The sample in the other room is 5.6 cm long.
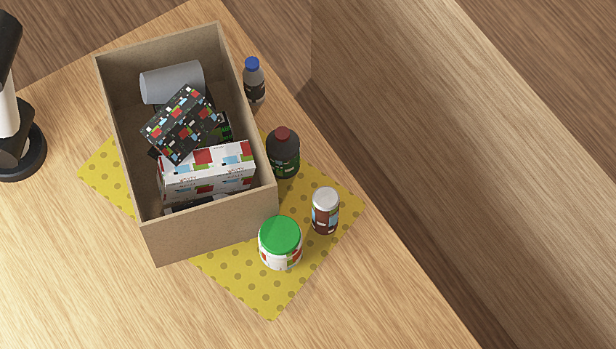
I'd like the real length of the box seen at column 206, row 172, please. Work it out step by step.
Distance ≈ 185.3 cm
Edges: (157, 181), (254, 162)
Span in pixels = √((254 − 157)² + (181 − 162)²) = 99 px
Focal length ≈ 960 px
Real span = distance × span in pixels ÷ focal length = 185.3 × 99 ÷ 960 = 19.1 cm
